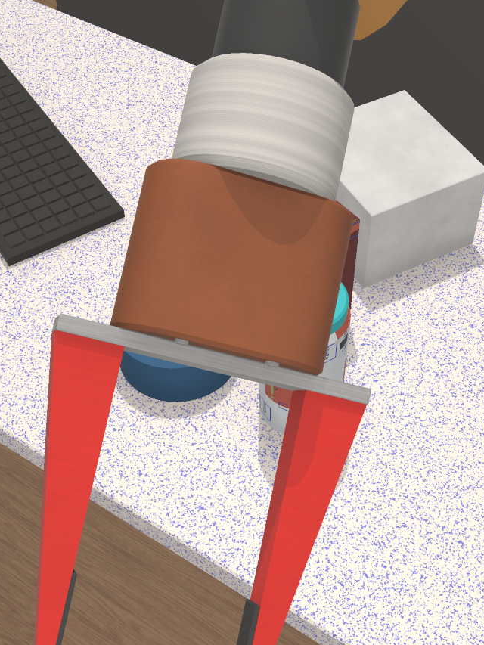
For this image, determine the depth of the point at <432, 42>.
1213 mm.
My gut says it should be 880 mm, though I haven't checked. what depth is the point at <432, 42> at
1213 mm.
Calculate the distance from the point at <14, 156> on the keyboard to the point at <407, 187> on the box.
431 mm.
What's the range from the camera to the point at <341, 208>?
366 mm.
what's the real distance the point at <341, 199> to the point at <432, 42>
385 mm.
